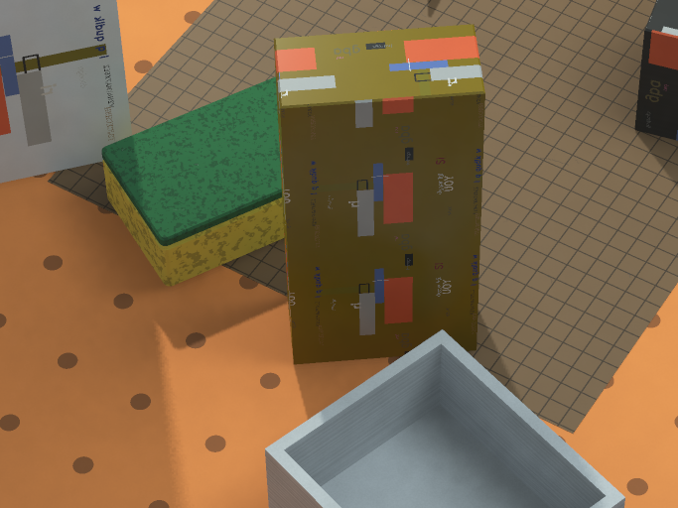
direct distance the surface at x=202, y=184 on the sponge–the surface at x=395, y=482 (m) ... 0.177
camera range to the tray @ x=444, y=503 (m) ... 1.167
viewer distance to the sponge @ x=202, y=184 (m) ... 1.245
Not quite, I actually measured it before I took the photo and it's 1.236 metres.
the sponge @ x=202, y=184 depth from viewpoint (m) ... 1.236
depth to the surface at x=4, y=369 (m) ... 1.214
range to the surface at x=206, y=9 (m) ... 1.362
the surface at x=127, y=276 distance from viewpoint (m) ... 1.248
